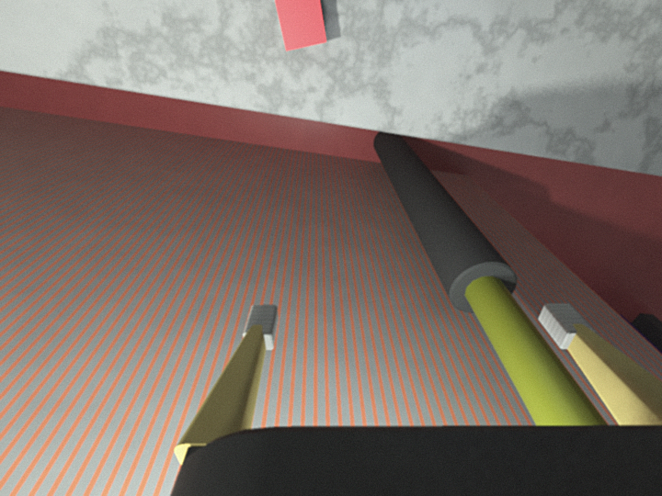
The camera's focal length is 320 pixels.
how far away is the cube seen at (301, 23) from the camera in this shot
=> Approximately 256 mm.
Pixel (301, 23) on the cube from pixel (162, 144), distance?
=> Roughly 779 mm in a straight line.
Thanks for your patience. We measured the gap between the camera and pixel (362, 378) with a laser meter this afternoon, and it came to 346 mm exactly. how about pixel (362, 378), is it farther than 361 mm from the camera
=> No
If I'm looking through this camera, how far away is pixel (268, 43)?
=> That's 273 mm.
